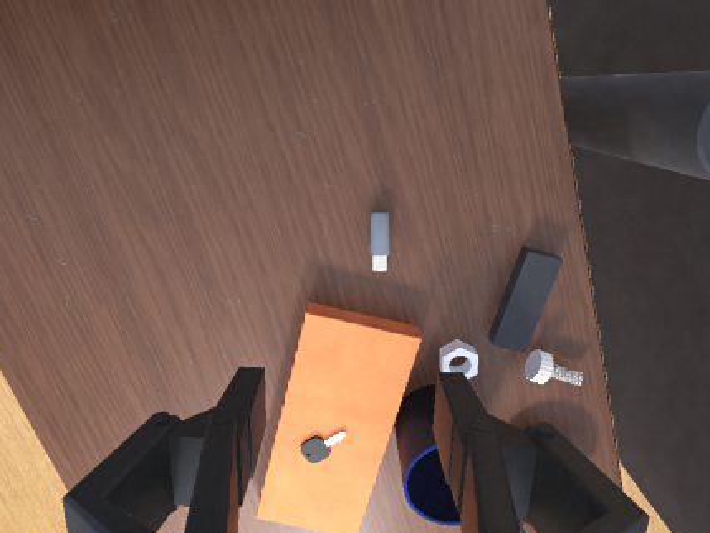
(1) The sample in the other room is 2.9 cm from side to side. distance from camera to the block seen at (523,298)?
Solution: 46.7 cm
